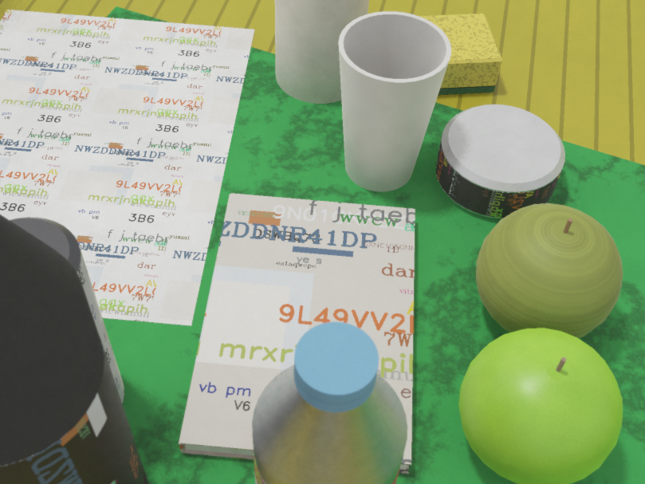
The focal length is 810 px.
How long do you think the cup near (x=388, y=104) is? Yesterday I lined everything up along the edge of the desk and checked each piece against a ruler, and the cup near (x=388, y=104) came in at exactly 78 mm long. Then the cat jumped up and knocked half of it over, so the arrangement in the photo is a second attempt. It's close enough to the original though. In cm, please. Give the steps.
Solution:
Actual span ≈ 7.8 cm (from the question)
Answer: 7.8 cm
